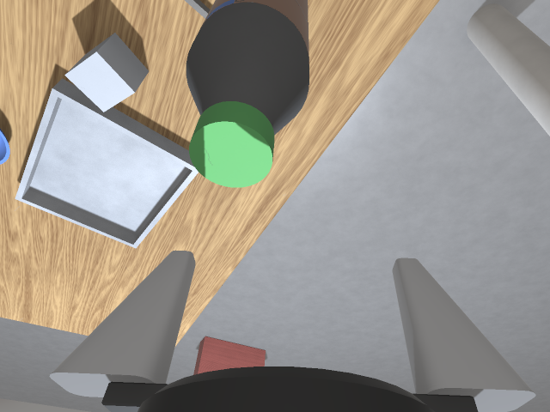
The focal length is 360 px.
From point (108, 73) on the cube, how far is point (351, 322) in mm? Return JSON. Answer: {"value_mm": 1970}
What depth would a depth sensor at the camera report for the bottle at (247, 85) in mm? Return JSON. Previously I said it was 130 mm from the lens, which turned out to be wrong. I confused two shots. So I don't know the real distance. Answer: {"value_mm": 135}
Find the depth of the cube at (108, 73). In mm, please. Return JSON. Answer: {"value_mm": 270}
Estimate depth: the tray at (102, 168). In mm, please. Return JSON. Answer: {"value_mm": 384}
